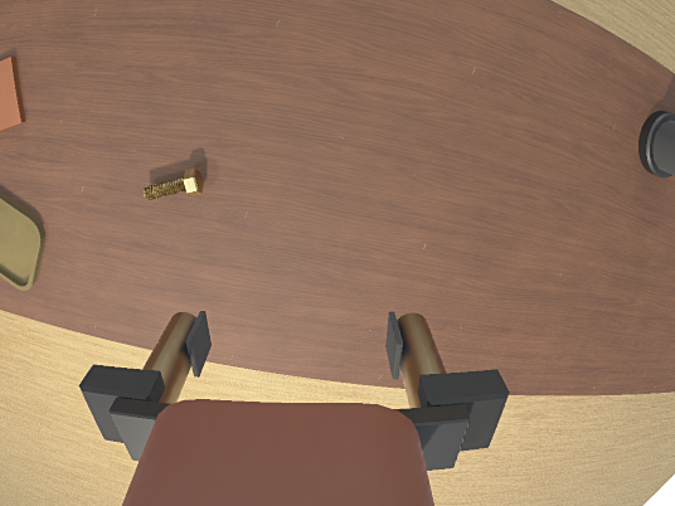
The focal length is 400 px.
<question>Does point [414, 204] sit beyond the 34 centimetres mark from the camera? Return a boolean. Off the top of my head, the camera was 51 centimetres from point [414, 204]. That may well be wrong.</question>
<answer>True.</answer>
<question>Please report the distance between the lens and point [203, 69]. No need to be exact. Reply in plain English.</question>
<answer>The camera is 36 centimetres from point [203, 69].</answer>
